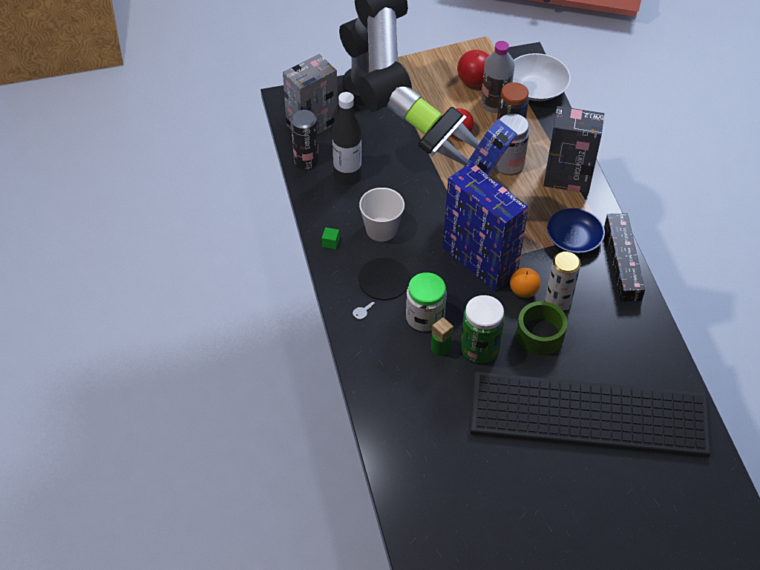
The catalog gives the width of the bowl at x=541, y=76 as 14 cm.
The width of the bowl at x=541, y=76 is 14 cm.
